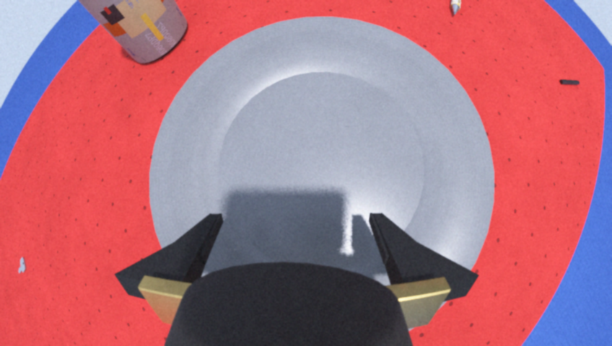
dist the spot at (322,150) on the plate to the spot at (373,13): 14.1 centimetres.
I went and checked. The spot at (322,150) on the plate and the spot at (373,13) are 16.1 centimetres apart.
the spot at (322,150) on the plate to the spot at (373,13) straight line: 16.1 centimetres.
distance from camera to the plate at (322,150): 17 centimetres.
